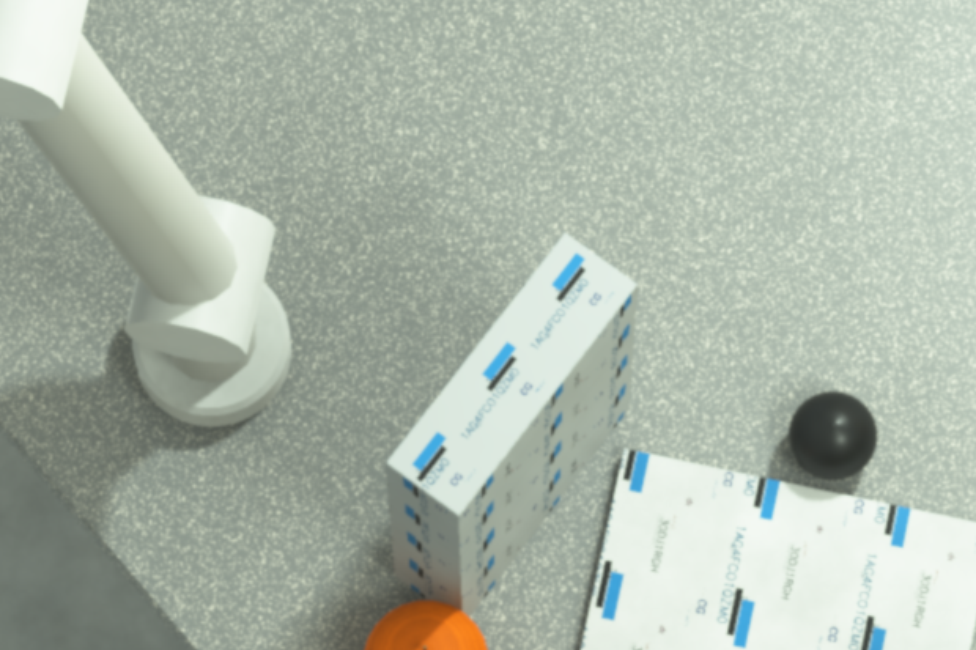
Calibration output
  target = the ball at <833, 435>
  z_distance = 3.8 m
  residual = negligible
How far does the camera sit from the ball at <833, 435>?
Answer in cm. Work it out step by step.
Distance ~ 380.0 cm (from the question)
So the depth is 380.0 cm.
